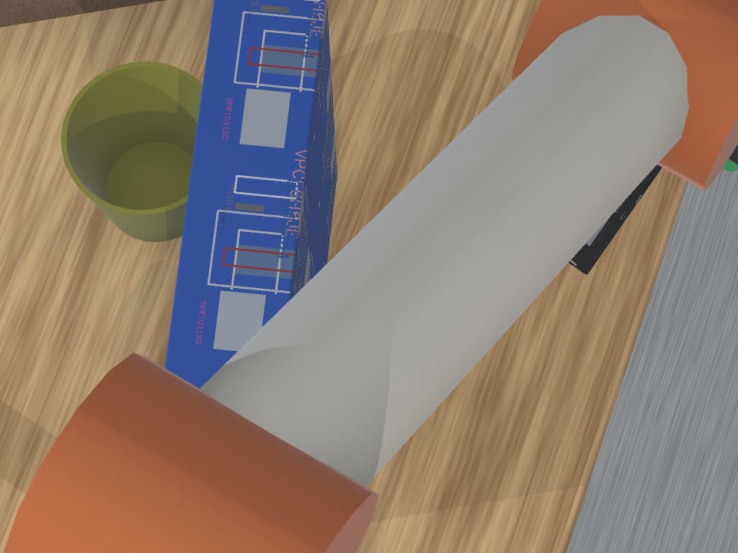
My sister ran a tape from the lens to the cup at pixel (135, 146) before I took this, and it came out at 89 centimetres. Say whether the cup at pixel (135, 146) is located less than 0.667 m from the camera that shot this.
No.

